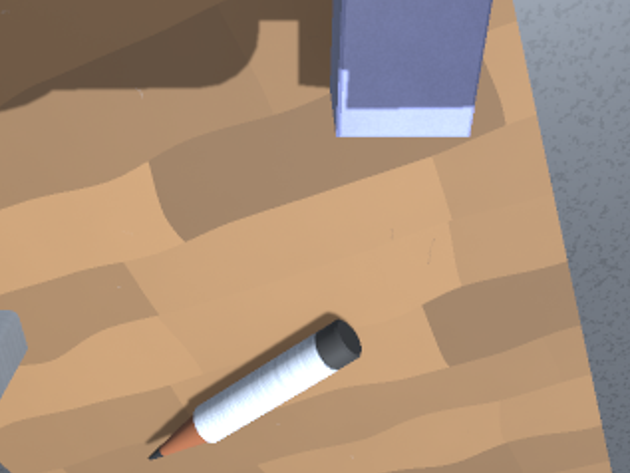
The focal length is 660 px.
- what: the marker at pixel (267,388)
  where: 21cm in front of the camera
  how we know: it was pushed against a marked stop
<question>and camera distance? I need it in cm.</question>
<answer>21 cm</answer>
